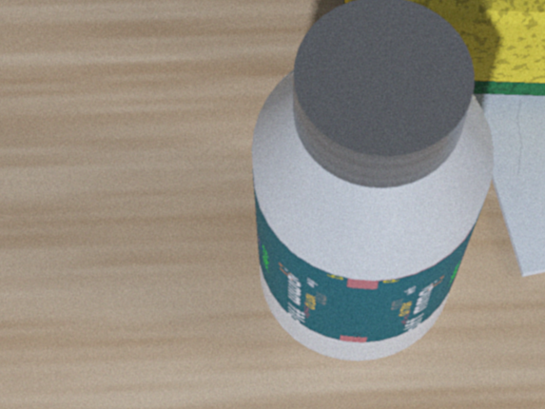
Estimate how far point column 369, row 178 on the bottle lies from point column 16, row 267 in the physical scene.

0.117 metres.

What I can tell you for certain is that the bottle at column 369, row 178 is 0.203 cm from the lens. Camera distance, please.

I think there's been a mix-up: it looks like 0.203 metres, not 0.203 cm.

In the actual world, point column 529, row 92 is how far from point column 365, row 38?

0.108 metres.

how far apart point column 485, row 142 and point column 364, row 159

0.036 metres.

